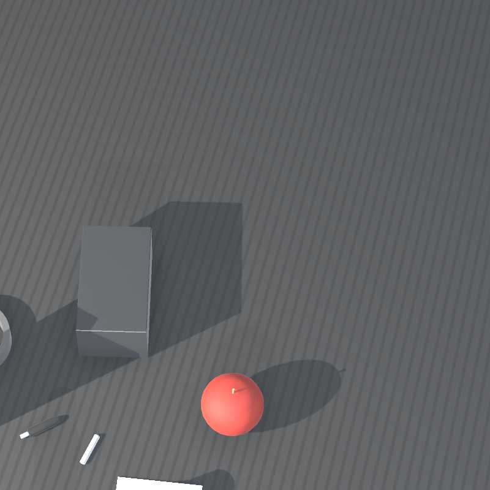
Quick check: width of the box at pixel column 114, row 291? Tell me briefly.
Close to 0.09 metres.

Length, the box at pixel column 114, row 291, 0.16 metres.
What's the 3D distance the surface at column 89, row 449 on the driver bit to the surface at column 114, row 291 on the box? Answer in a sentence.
It comes to 0.19 metres.

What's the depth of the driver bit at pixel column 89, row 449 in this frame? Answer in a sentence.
The camera is 1.86 metres from the driver bit at pixel column 89, row 449.

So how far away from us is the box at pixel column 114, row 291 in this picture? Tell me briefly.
Depth: 1.88 metres.

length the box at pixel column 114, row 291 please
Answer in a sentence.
It's 0.16 metres.

